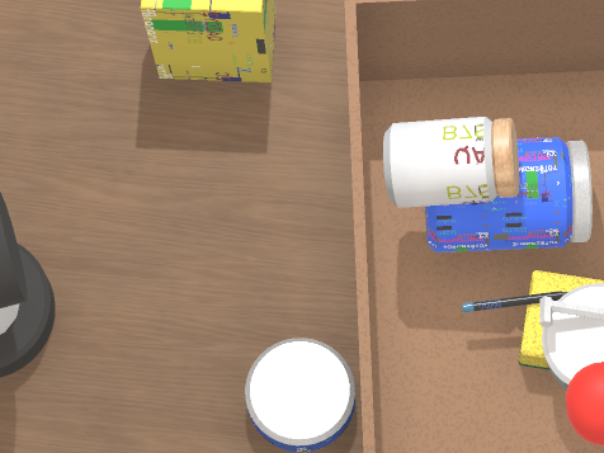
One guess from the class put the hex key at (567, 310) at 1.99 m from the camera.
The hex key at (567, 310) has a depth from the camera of 1.67 m.
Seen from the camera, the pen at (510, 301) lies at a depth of 1.73 m.
